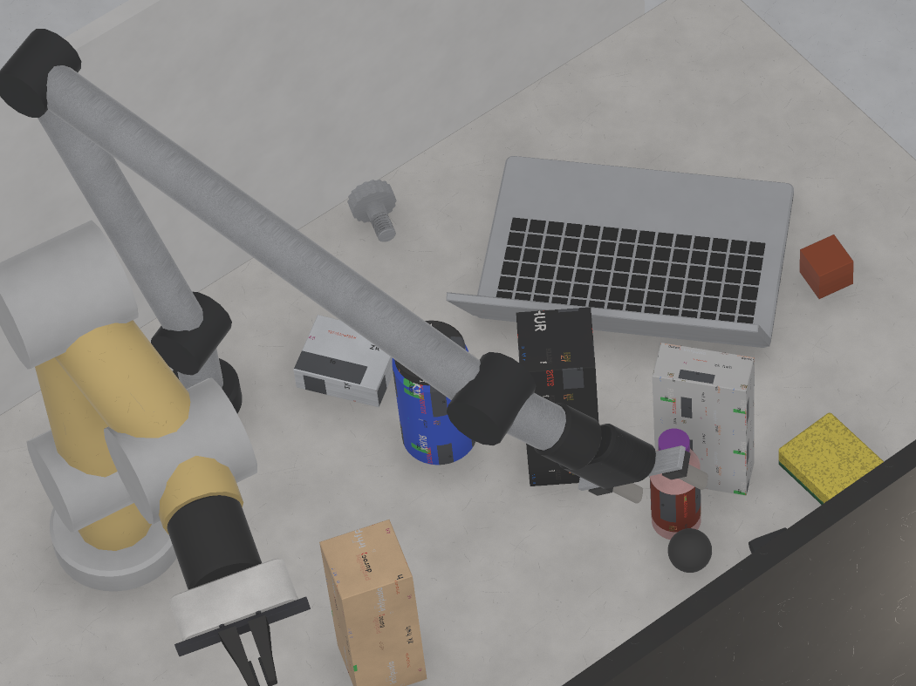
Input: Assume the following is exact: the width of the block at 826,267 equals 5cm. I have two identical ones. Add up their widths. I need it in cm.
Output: 10
